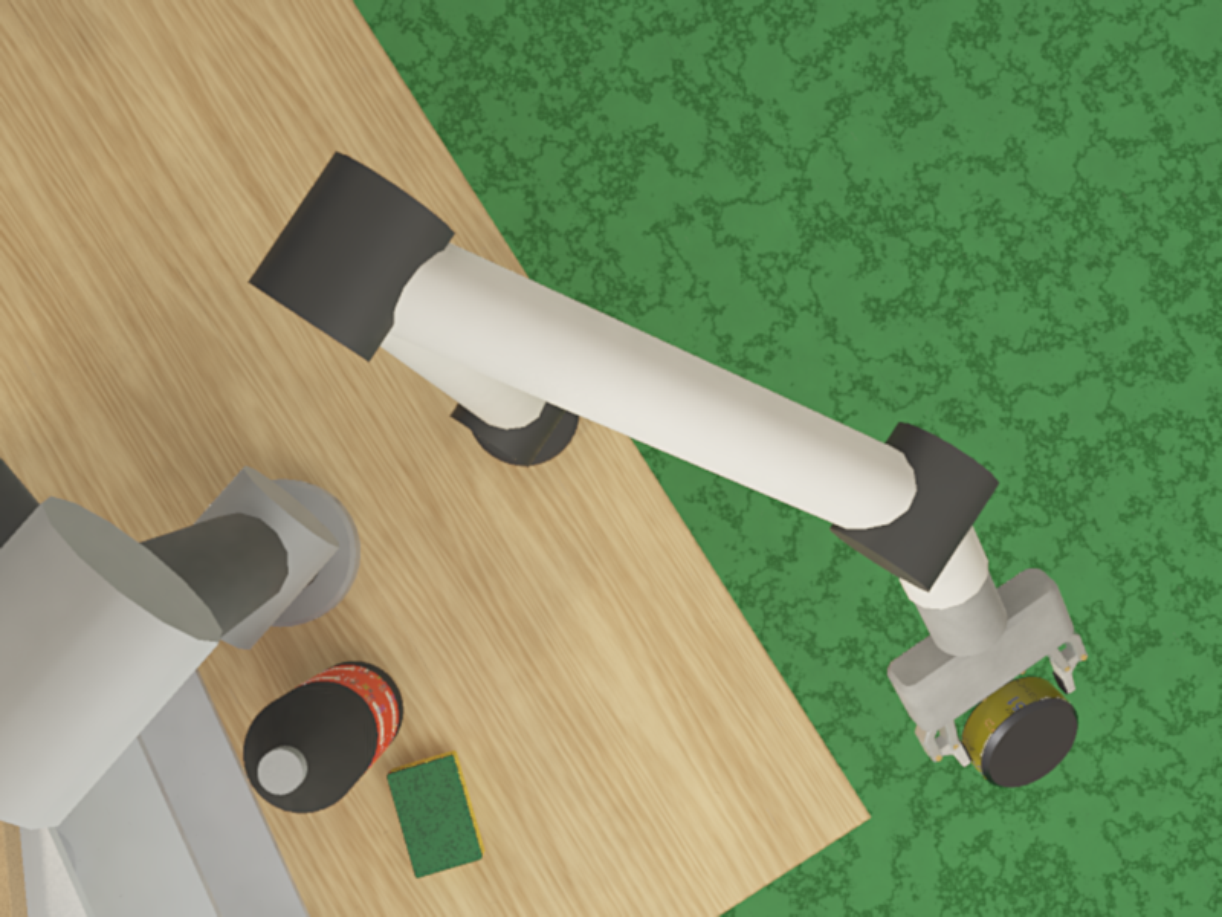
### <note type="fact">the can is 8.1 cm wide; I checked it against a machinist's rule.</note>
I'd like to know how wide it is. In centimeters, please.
The can measures 8.1 cm across.

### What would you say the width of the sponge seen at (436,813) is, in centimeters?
For the sponge seen at (436,813), the width is 6.4 cm.

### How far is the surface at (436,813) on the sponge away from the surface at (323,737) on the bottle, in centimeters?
The direct distance between the surface at (436,813) on the sponge and the surface at (323,737) on the bottle works out to 26.4 cm.

